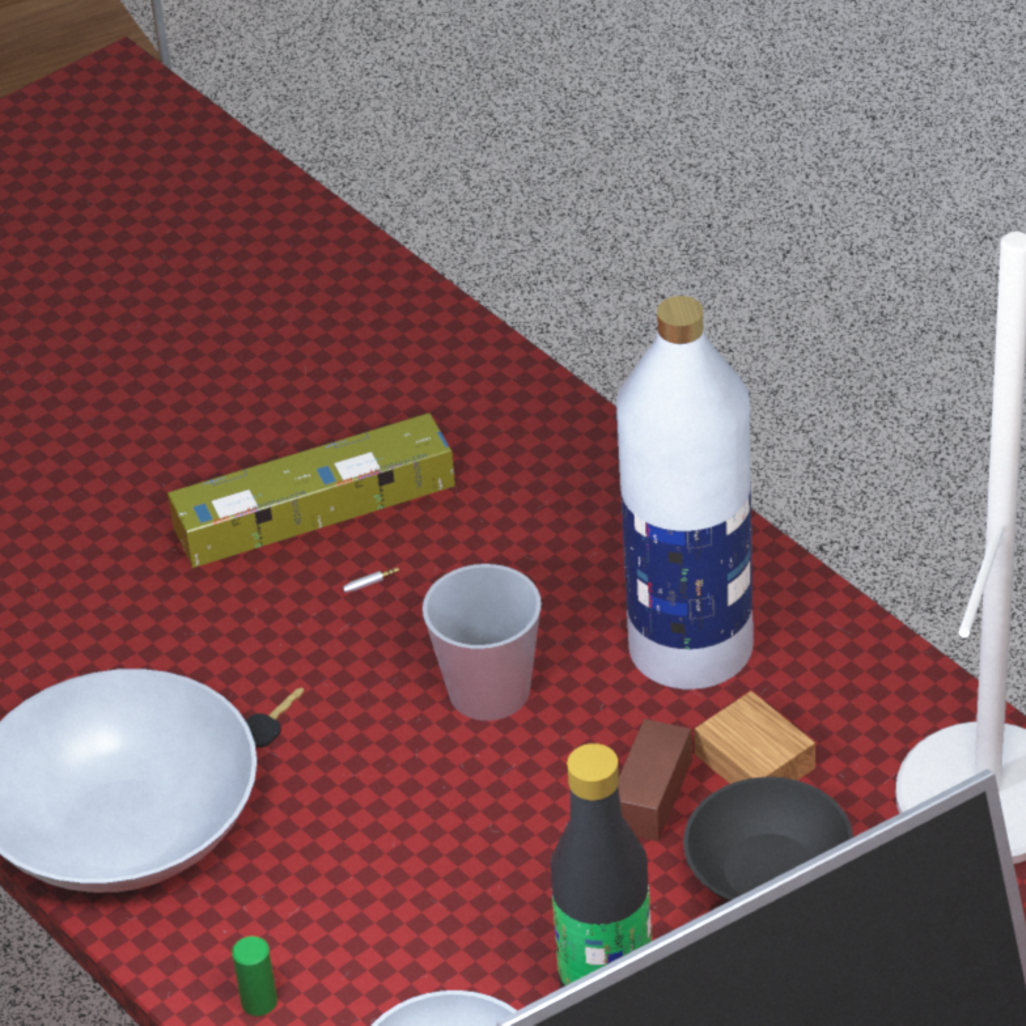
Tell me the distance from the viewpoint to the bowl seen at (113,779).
Approx. 2.4 m.
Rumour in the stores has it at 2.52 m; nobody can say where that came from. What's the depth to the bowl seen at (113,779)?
Approx. 2.4 m.
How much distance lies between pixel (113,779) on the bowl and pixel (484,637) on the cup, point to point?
Approx. 0.27 m.
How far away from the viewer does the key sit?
Approx. 2.44 m.
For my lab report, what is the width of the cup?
Approx. 0.07 m.
